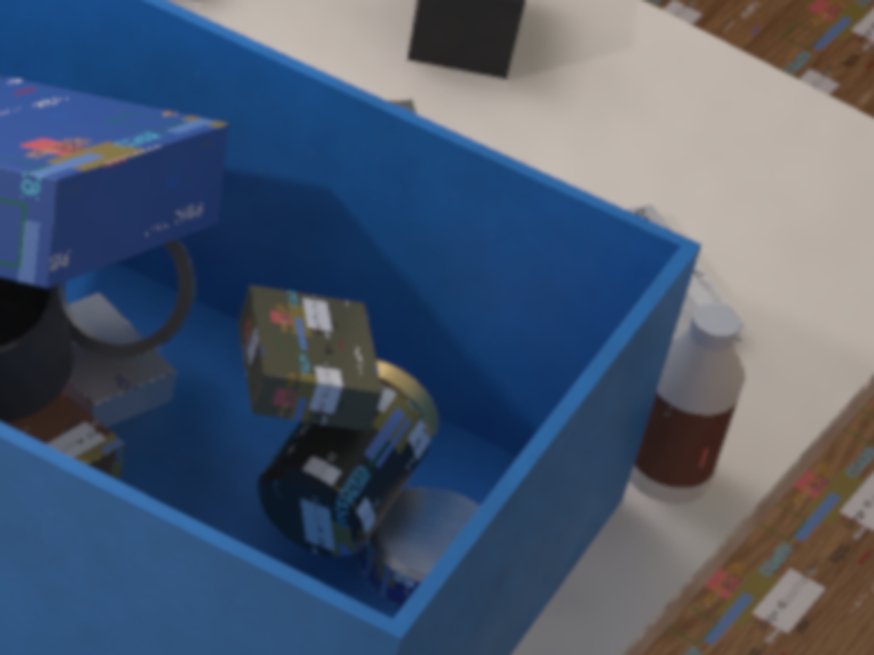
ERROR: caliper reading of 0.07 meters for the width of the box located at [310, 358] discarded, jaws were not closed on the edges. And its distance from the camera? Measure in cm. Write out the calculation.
Physical span ≈ 8.2 cm
Edge pixels: (242, 348), (377, 369)
Span in pixels = √((377 − 242)² + (369 − 348)²) = 137 px
Focal length ≈ 3200 px
Distance from the camera = focal length × physical span / span in pixels = 3200 × 8.2 / 137 = 191.5 cm
